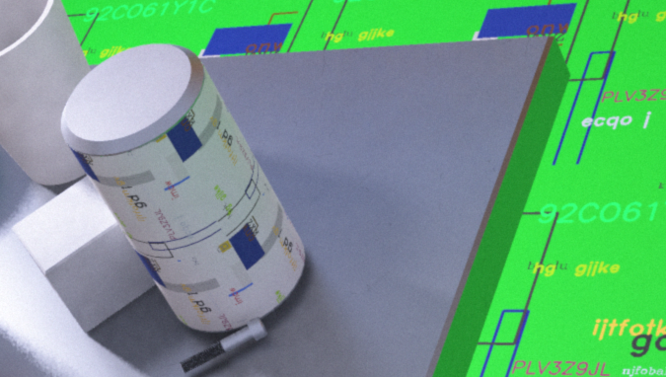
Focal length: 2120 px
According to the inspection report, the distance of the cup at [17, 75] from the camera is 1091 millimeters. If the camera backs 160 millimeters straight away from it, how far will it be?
That would be 1251 millimeters.
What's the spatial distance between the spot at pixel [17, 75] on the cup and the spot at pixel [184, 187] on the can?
Straight line: 177 millimeters.
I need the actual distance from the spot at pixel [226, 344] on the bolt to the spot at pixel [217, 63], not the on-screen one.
I get 226 millimeters.
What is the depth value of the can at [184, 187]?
Depth: 953 millimeters.
